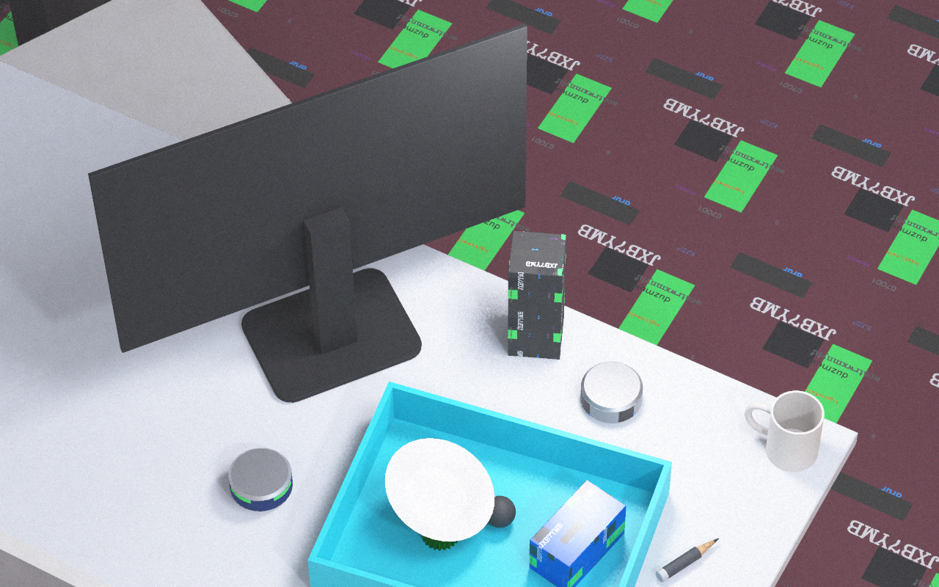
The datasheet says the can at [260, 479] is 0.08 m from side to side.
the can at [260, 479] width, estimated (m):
0.08
